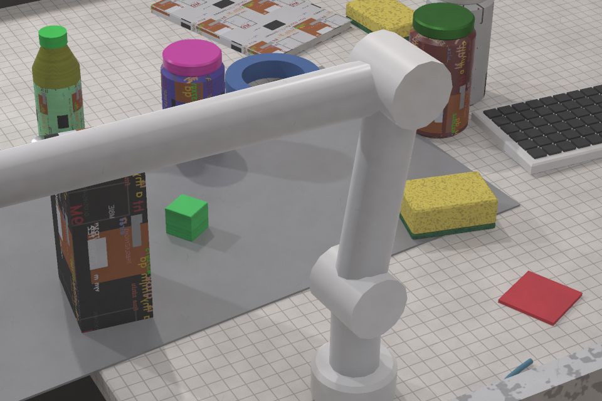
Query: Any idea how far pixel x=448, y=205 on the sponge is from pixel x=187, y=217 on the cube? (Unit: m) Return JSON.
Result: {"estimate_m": 0.26}
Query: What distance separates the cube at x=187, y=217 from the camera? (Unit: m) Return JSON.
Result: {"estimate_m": 1.38}
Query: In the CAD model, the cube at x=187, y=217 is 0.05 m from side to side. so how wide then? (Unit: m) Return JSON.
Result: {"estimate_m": 0.05}
